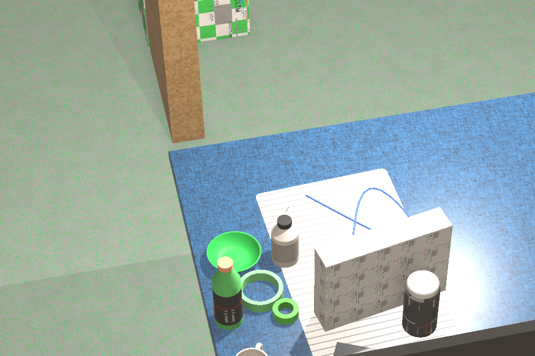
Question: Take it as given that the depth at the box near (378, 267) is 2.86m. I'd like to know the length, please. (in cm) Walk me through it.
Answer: Distance = 286.0 cm (given)
Edge pixels: (314, 291), (450, 246)
Span in pixels = √((450 - 314)² + (291 - 246)²) = 143 px
Focal length ≈ 1400 px
True span = distance · span in pixels / focal length = 286.0 · 143 / 1400 = 29.2 cm
